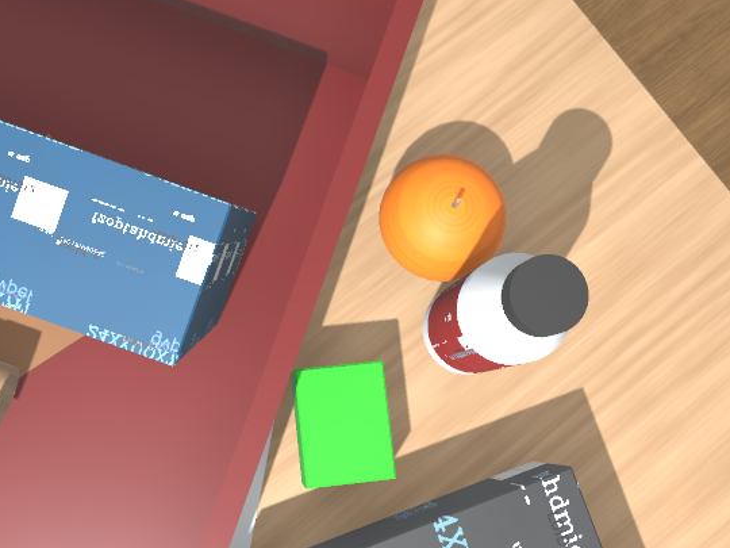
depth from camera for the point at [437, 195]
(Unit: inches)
approximately 19 inches
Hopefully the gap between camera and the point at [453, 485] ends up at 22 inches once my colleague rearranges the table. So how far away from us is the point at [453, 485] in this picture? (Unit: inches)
approximately 20 inches
